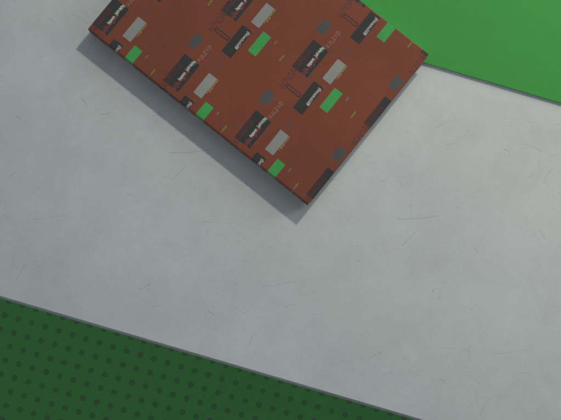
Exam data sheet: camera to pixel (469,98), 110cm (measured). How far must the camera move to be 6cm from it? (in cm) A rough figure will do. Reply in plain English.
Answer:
It works out to 104cm.
